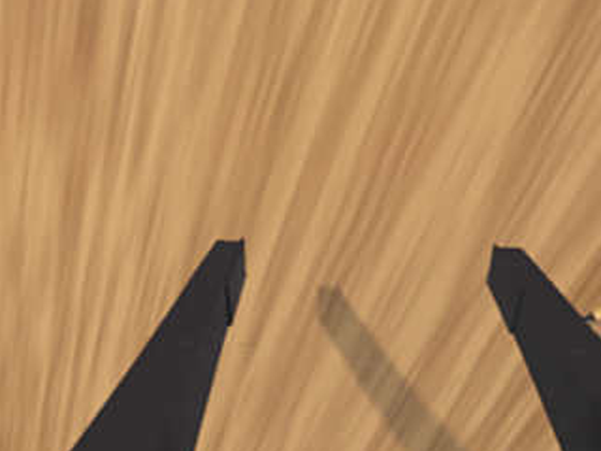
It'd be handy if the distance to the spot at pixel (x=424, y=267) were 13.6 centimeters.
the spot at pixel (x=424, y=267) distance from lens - 17.3 centimeters
